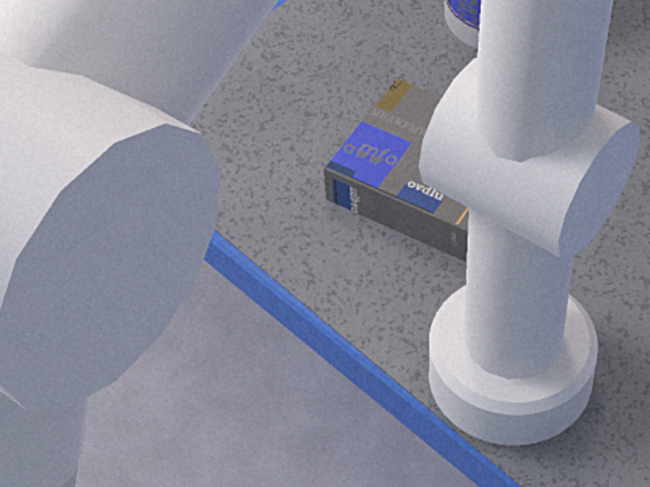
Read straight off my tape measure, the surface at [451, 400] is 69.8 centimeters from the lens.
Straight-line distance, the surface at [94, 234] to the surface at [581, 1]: 28.2 centimeters.
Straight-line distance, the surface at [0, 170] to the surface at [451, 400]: 46.2 centimeters.
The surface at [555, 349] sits 68.3 centimeters from the camera.
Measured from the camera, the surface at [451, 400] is 69.8 centimeters away.
